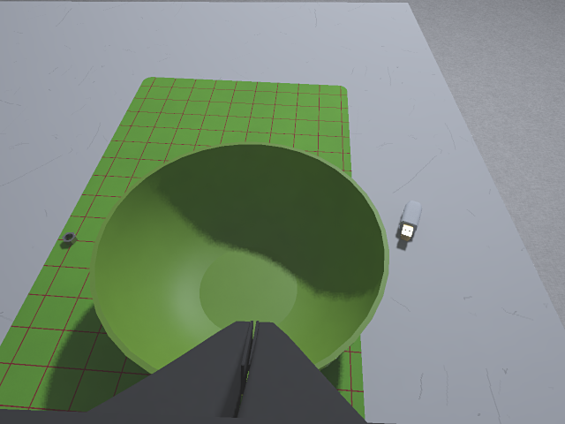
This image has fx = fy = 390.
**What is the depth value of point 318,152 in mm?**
About 405 millimetres from the camera.

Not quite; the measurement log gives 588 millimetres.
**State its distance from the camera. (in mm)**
According to the information above, 588 millimetres.

